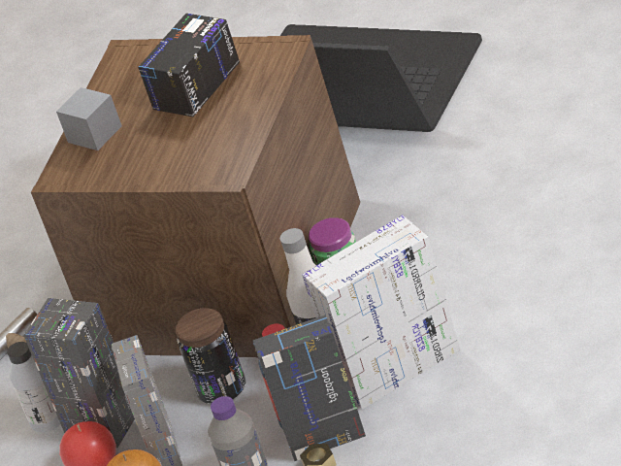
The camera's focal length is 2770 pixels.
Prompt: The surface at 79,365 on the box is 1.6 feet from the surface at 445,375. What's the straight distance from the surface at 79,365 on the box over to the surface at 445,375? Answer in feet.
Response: 1.6

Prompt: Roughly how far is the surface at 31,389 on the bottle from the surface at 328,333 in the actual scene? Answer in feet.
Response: 1.5

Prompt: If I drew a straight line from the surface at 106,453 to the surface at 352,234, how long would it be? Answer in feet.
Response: 1.5

